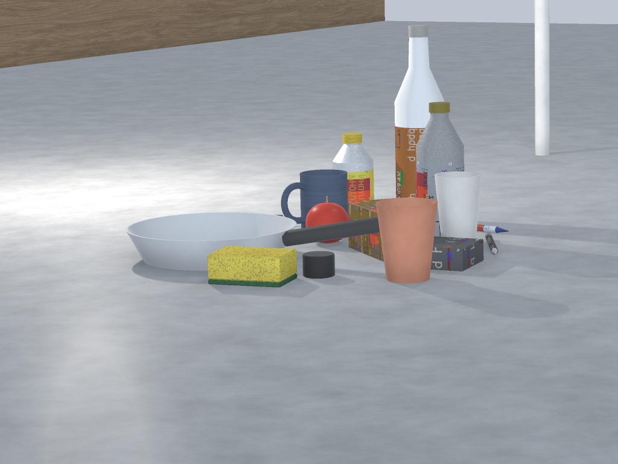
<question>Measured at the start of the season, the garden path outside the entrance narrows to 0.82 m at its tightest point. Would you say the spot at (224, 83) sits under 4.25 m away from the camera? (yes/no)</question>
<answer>No.</answer>
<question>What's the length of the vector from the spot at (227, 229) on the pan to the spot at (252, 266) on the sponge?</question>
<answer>0.32 m.</answer>
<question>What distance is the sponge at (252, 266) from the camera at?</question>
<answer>2.44 m.</answer>
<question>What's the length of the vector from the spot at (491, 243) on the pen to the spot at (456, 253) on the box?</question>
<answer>0.16 m.</answer>
